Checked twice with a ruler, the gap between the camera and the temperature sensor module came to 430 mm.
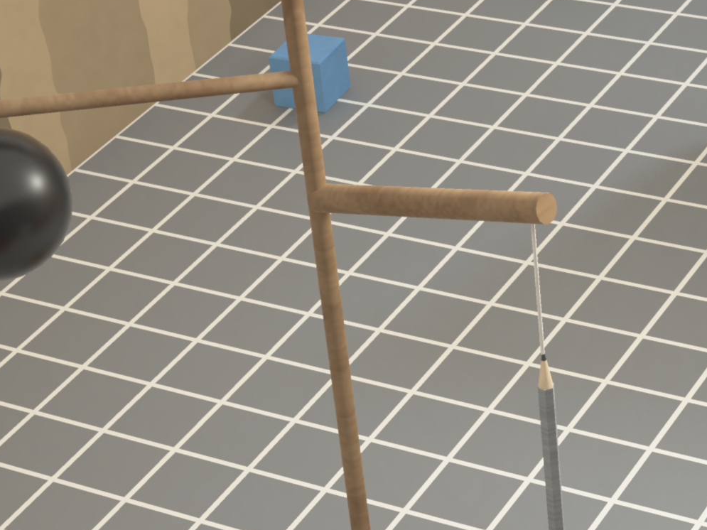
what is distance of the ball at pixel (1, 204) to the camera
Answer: About 1007 mm
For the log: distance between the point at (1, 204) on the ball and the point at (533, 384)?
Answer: About 496 mm
